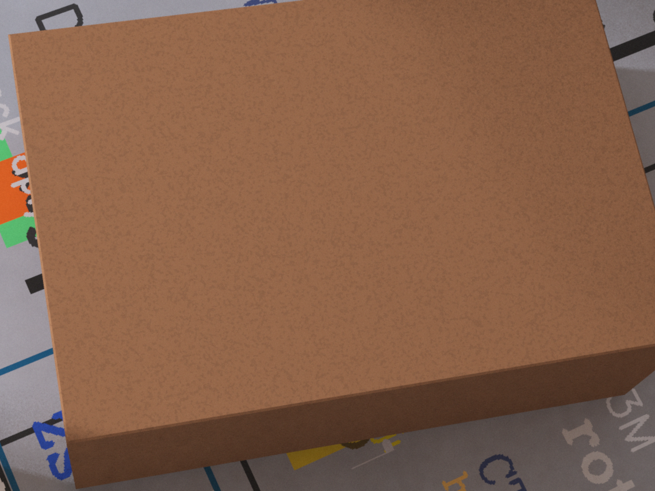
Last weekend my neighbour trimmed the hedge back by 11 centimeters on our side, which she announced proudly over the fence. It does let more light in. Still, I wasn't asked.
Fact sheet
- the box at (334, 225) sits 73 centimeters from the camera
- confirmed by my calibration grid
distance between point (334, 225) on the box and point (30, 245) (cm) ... 19.4
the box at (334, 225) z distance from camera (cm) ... 73
